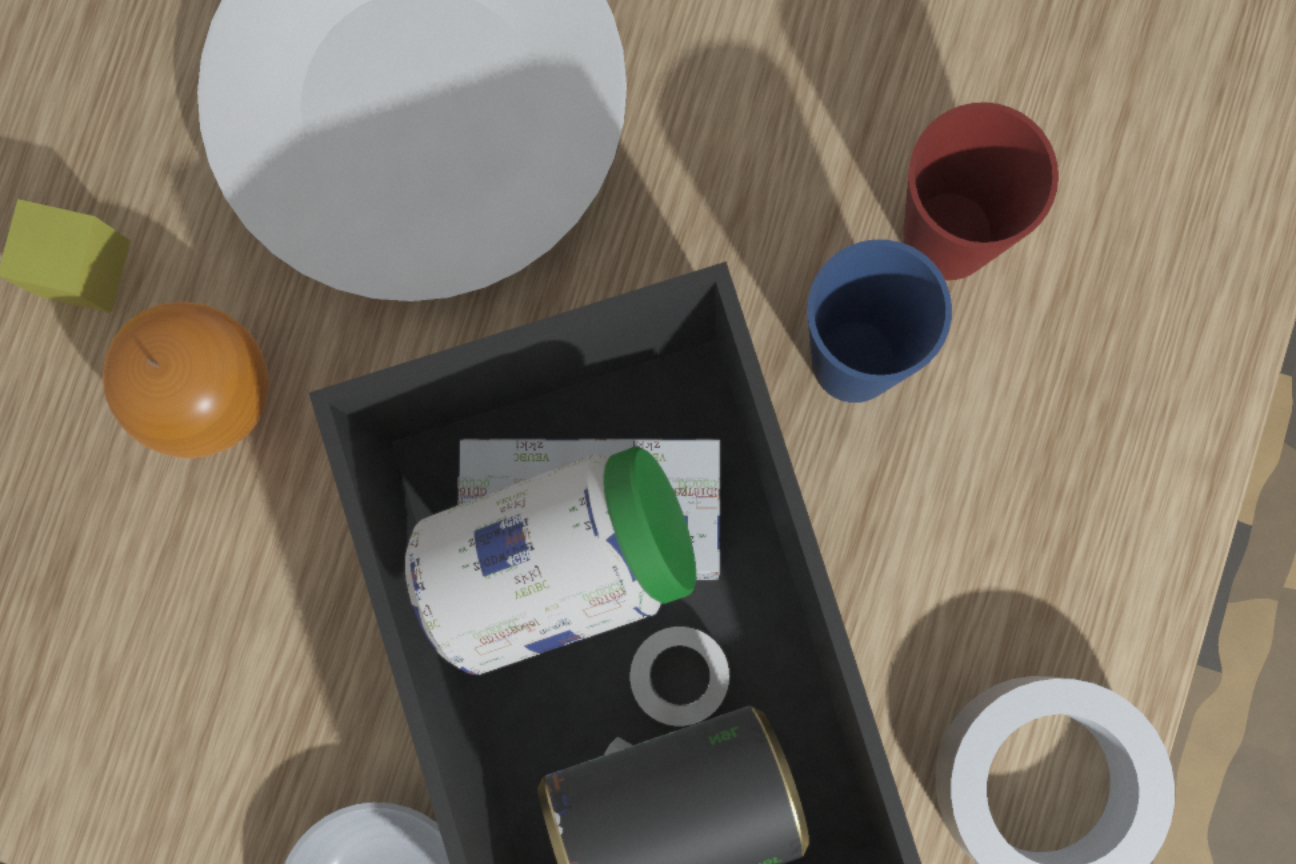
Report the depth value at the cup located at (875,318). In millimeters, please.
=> approximately 703 mm
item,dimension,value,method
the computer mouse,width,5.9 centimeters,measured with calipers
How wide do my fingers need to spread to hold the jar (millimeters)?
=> approximately 73 mm
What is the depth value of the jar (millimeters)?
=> approximately 549 mm
